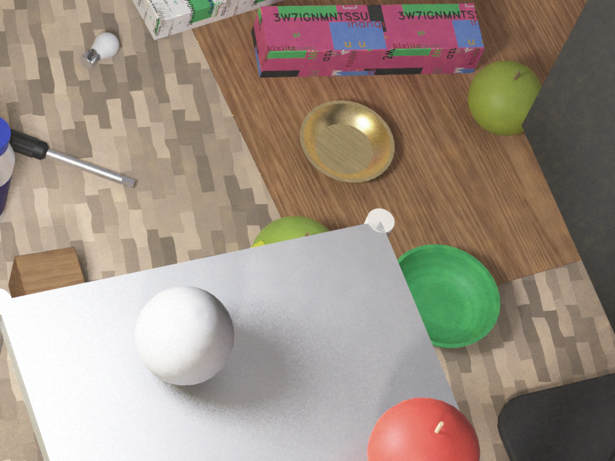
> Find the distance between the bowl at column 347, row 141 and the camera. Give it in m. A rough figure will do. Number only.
2
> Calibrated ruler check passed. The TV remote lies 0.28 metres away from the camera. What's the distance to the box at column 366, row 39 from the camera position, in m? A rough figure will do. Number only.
2
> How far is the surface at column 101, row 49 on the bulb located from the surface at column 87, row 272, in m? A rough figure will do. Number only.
0.2
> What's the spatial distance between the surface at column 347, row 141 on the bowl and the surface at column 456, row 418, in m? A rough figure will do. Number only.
0.6
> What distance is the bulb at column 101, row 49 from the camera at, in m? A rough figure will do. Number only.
1.9
